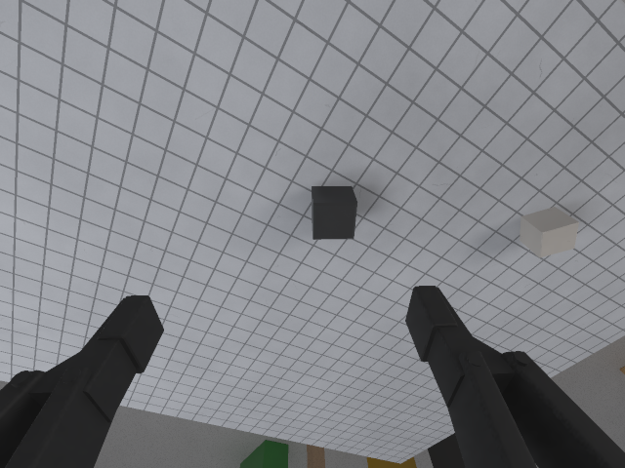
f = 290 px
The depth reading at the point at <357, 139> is 17.8cm.
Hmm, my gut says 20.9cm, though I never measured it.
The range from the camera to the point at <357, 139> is 17.8cm.
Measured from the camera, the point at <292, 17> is 14.3cm away.
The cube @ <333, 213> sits 17.5cm from the camera.
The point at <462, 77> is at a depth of 16.1cm.
